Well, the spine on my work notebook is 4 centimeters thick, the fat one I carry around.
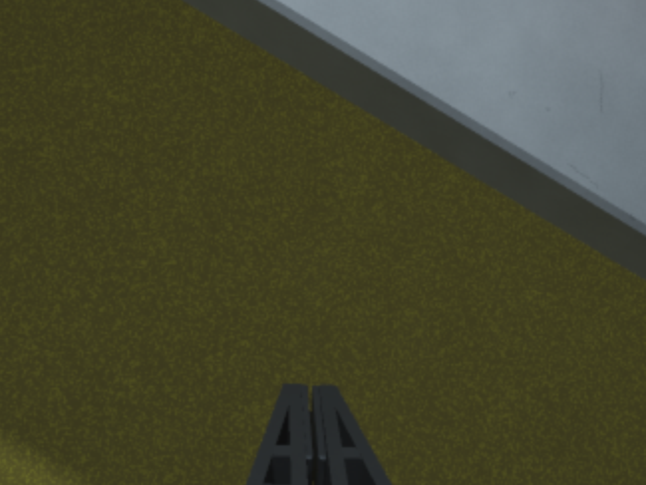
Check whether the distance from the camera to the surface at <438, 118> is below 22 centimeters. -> yes
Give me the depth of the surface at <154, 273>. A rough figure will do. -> 94 centimeters
